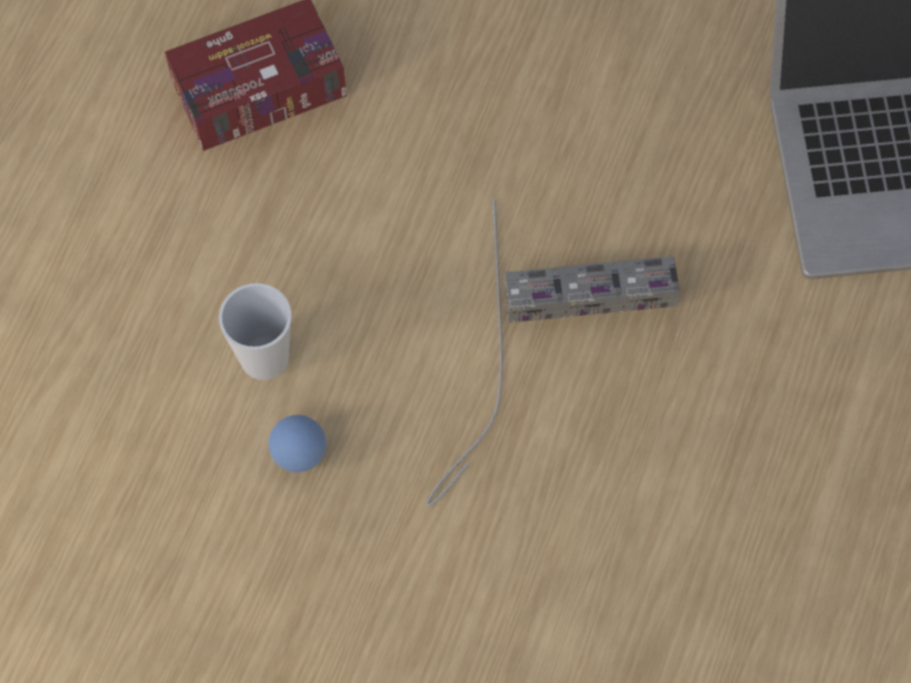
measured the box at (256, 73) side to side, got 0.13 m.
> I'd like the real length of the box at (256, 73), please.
Approximately 0.2 m.
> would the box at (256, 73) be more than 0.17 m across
Nope.
